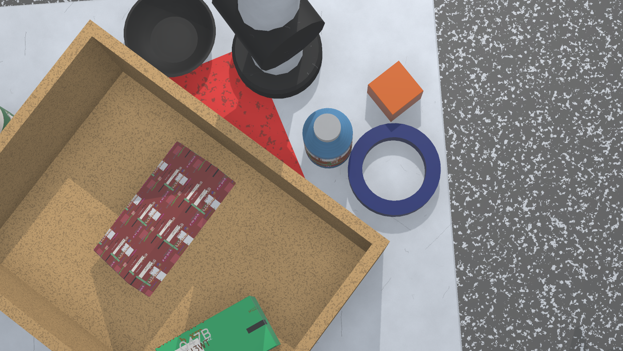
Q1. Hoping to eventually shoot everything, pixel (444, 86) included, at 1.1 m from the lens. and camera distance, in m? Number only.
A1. 1.951

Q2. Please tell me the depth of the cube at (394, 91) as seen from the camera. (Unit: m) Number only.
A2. 1.265

